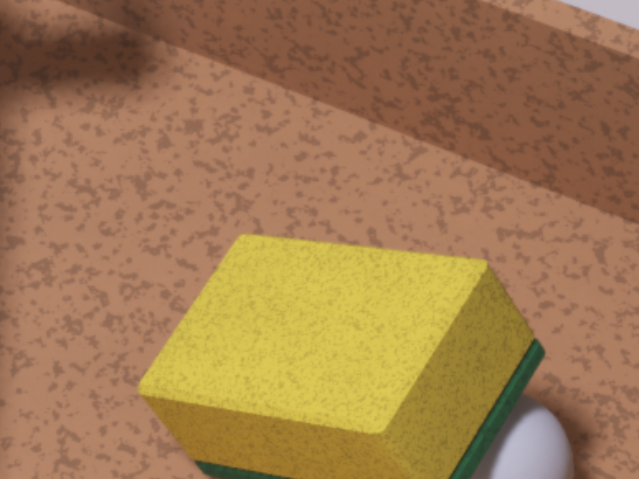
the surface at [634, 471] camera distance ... 31.3in
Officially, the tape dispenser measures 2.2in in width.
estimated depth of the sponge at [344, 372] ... 28.8in
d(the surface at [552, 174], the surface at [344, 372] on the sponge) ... 5.5in
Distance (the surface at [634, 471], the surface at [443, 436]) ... 3.5in
